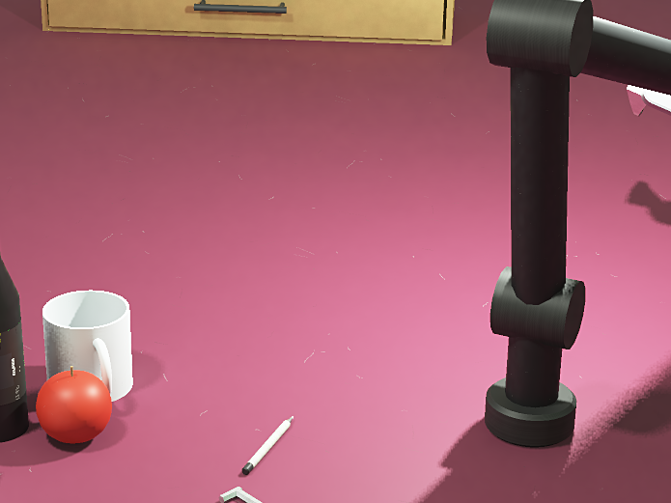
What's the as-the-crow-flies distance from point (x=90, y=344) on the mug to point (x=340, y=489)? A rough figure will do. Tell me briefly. Around 0.3 meters, point to point.
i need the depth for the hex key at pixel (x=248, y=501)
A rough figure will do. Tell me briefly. Somewhere near 1.5 meters.
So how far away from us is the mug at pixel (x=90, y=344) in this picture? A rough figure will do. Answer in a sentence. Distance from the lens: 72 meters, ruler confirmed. That 72 meters doesn't fit this picture. I'd estimate 1.6 meters.
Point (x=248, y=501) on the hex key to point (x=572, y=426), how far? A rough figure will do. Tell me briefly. Straight line: 0.3 meters.
